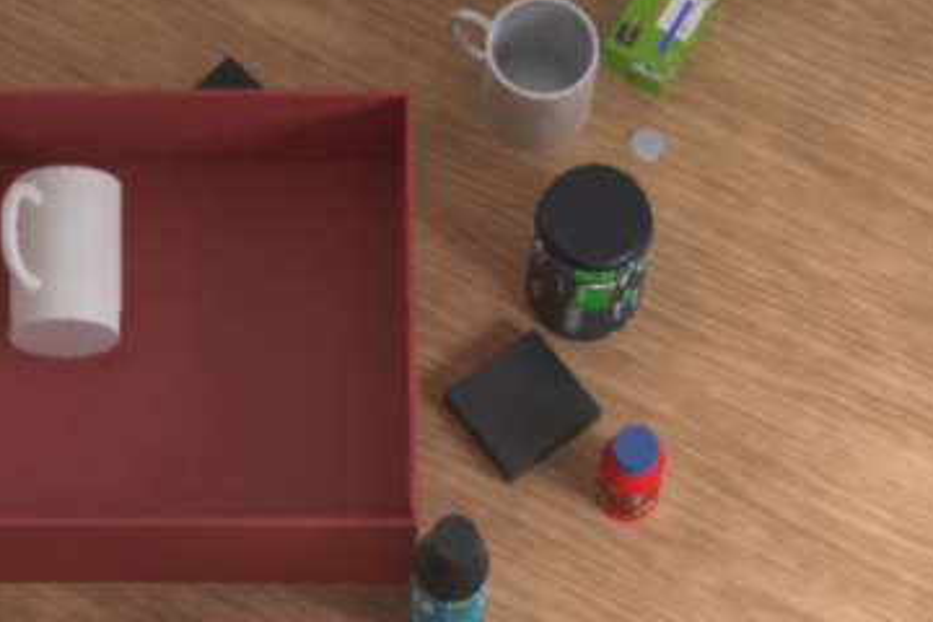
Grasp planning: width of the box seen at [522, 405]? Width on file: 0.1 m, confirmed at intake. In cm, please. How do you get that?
True size = 10.0 cm (from the question)
There's nothing to calculate: the width is 10.0 cm.
